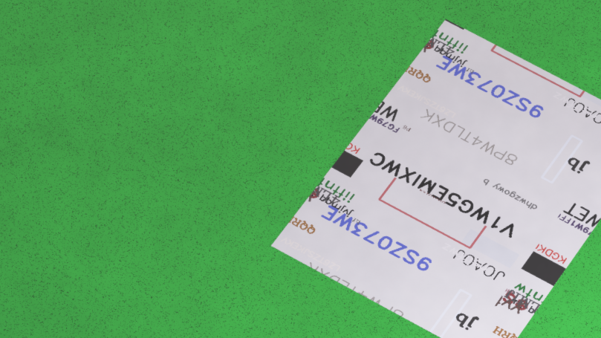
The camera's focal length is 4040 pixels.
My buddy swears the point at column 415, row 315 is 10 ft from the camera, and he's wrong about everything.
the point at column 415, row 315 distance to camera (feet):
11
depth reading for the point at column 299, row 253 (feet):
11
